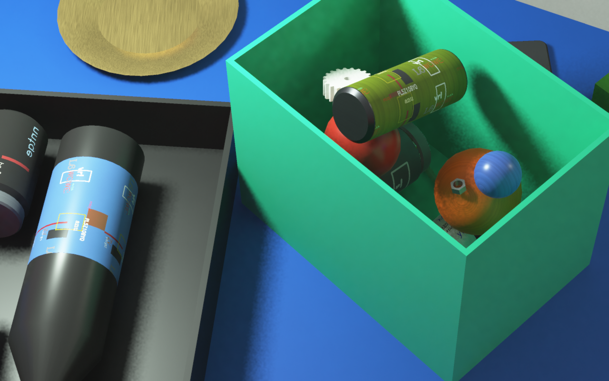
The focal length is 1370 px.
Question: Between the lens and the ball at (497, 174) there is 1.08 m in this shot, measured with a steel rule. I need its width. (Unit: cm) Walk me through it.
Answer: Depth ≈ 108.0 cm (as stated)
Edge pixels: (474, 174), (521, 174)
Apparent span = 521 - 474 = 47 px
True span = depth · apparent span / focal length = 108.0 · 47 / 1370 = 3.7 cm
